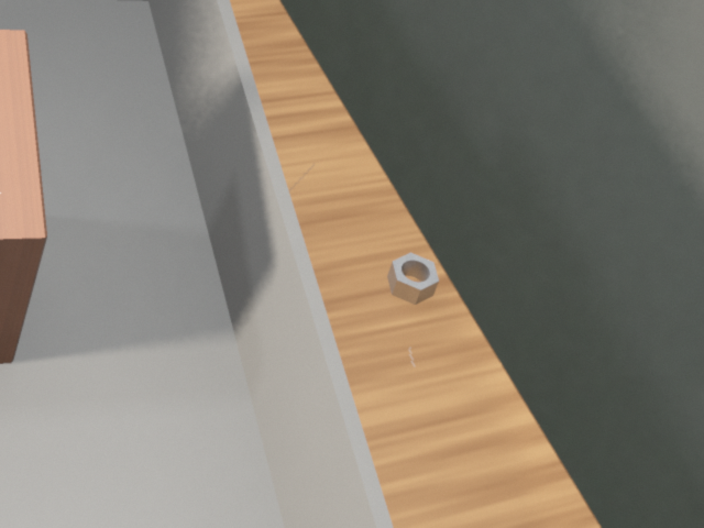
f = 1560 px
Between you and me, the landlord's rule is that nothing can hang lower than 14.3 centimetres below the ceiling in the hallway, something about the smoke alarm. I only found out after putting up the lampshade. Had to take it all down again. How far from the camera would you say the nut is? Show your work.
Real size ≈ 1.8 cm
Endpoints: (389, 268), (434, 288)
Size in the image = √((434 − 389)² + (288 − 268)²) = 49 px
Depth = focal length × real size ÷ size in the image = 1560 × 1.8 ÷ 49 = 57.3 cm
